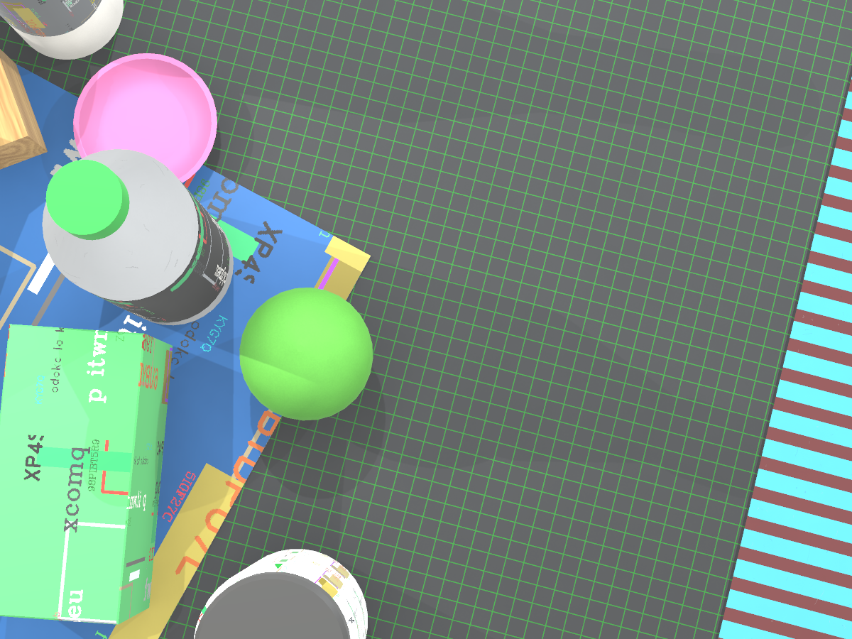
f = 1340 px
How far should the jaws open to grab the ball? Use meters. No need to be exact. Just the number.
0.06
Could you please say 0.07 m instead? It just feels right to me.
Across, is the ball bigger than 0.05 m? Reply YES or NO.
YES
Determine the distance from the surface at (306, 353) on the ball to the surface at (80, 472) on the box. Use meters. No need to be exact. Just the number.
0.12
